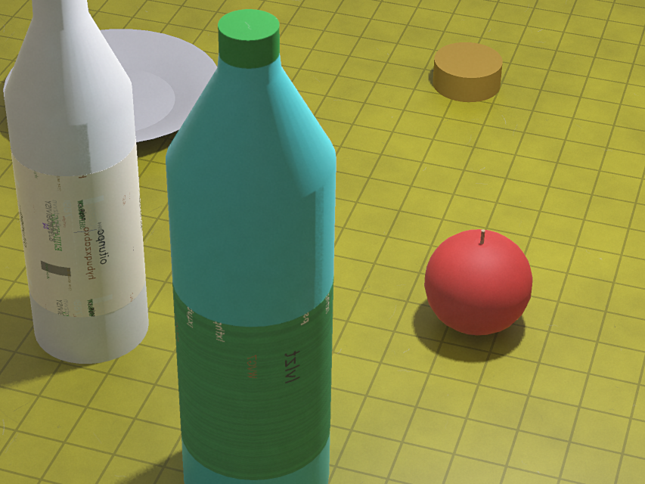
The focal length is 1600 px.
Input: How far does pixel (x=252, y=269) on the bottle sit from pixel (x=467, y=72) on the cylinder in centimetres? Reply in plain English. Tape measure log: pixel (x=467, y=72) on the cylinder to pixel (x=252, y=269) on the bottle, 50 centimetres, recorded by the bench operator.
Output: Using the given value, 50 centimetres.
